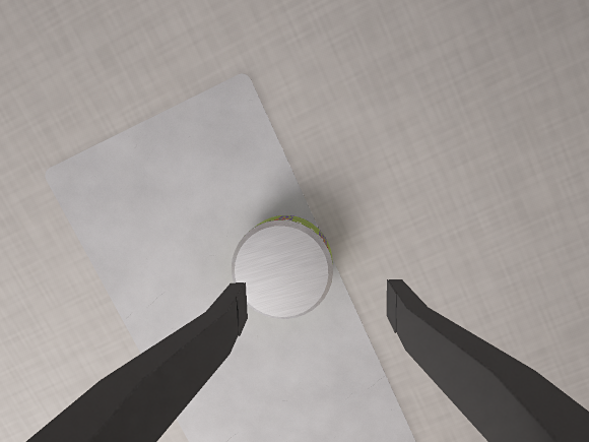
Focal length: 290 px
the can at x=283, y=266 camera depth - 24cm
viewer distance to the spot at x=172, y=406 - 9.7cm
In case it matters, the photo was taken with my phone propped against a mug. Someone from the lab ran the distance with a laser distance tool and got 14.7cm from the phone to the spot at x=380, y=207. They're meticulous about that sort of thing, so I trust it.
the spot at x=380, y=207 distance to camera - 14.7cm
